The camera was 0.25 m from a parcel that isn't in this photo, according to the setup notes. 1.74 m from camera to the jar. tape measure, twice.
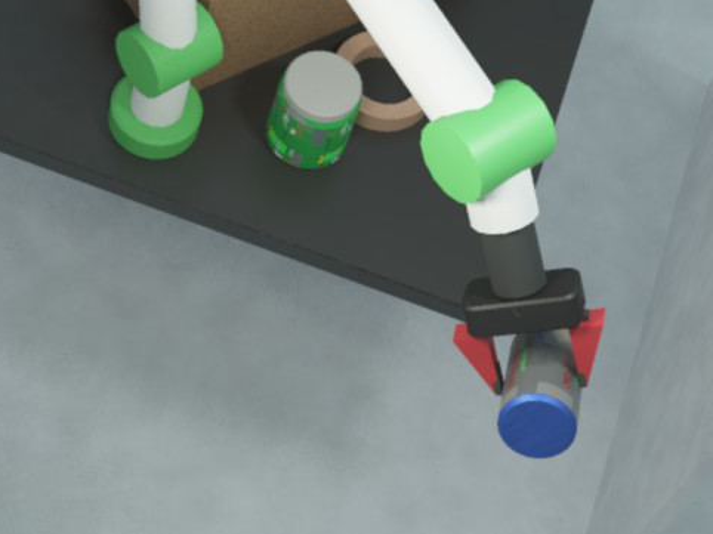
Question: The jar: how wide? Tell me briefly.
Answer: 0.07 m

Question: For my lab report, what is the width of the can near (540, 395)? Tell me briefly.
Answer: 0.05 m wide.

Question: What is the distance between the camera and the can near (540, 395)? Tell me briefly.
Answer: 1.43 m.

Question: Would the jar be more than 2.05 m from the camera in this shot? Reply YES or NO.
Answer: NO

